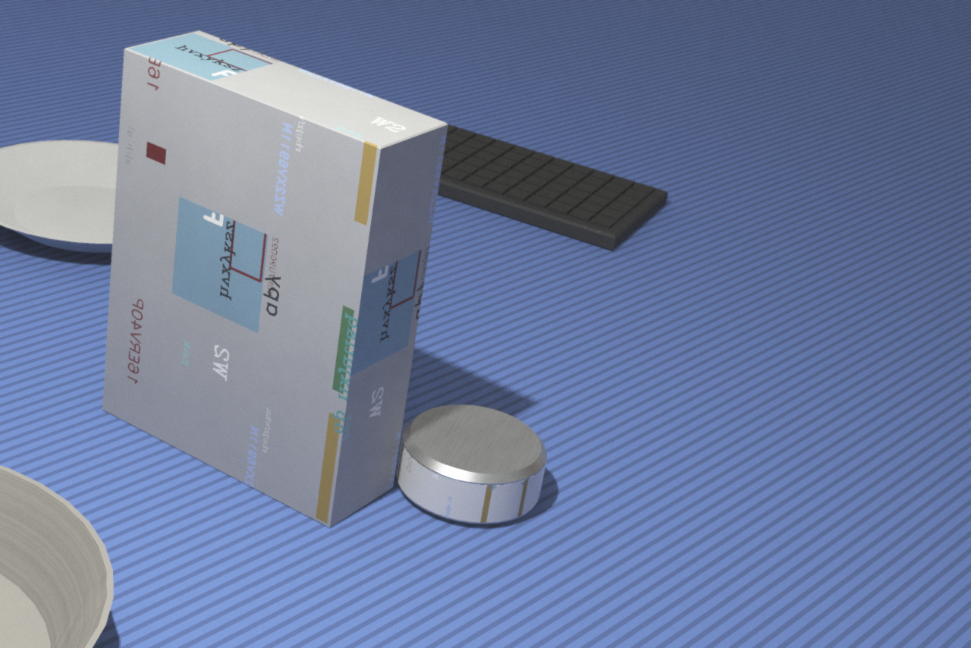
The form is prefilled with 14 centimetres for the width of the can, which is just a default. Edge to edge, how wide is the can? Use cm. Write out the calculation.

Distance from the camera ≈ 96.1 cm
Edge pixels: (400, 453), (543, 477)
Span in the image = √((543 − 400)² + (477 − 453)²) = 145 px
Focal length ≈ 1680 px
Physical span = distance from the camera × span in the image / focal length = 96.1 × 145 / 1680 = 8.3 cm
